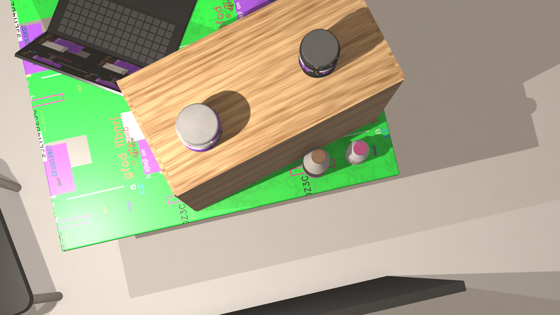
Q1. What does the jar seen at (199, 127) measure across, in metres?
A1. 0.08 metres wide.

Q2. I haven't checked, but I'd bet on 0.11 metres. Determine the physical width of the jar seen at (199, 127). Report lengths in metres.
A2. It measures about 0.08 metres.

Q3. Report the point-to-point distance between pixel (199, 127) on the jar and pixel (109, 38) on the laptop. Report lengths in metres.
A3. Estimated: 0.74 metres.

